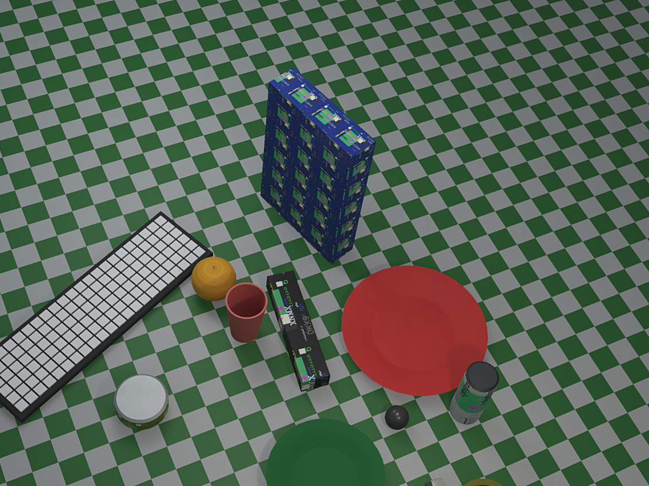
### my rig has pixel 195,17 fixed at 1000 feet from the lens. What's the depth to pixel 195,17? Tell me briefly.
I think there's been a mix-up: it looks like 6.9 feet, not 1000 feet.

